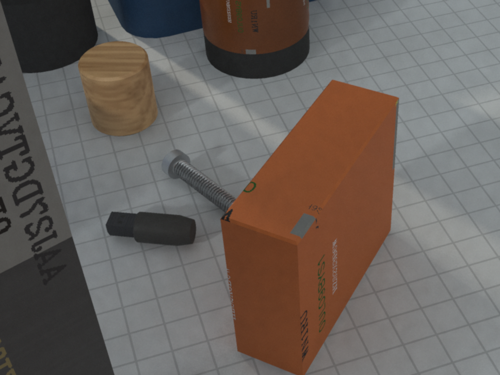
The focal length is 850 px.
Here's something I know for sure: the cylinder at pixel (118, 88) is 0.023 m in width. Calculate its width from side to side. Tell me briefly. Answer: 0.023 m
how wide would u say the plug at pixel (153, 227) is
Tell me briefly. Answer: 0.009 m wide.
